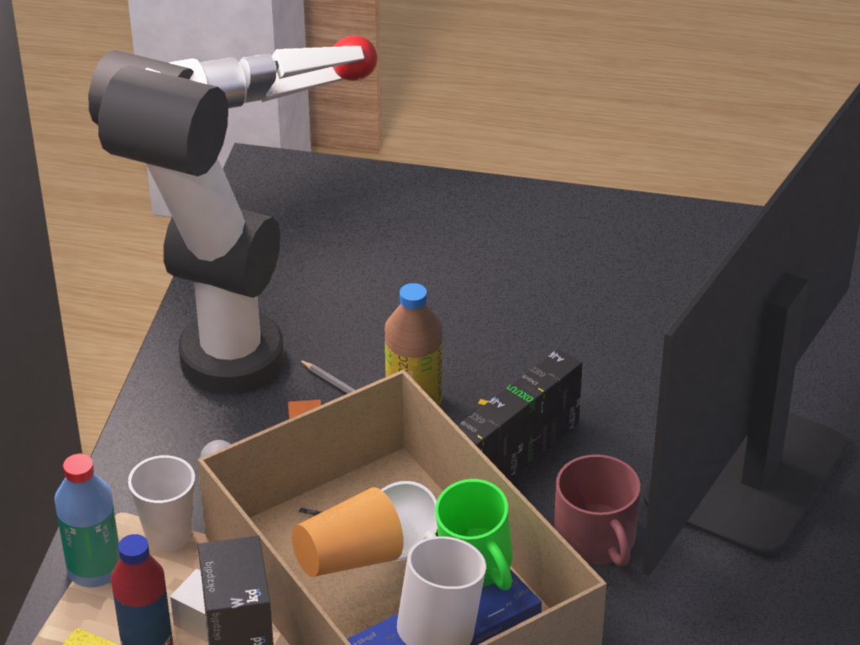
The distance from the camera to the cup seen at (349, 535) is 2.15 meters.
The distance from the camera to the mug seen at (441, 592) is 2.04 meters.
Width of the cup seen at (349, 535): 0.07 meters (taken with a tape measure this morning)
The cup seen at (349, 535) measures 0.07 meters across.
